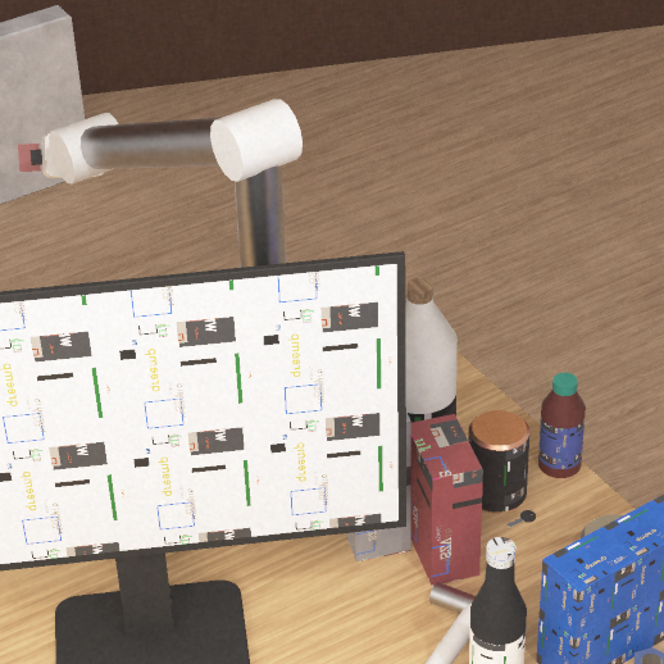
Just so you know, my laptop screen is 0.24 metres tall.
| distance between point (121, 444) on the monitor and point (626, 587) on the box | 0.57 metres |
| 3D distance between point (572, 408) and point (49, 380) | 0.71 metres |
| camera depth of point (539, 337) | 3.79 metres |
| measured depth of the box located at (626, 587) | 2.03 metres |
